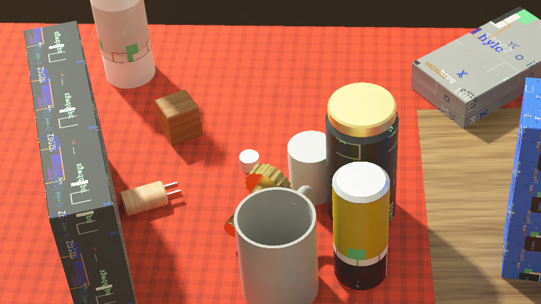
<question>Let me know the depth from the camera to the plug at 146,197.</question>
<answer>44.5 inches</answer>
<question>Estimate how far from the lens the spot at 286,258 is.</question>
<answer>38.3 inches</answer>
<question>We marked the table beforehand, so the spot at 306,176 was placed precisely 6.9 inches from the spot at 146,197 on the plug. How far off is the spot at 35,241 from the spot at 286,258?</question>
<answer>12 inches</answer>
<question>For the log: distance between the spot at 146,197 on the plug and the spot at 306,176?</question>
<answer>6.9 inches</answer>
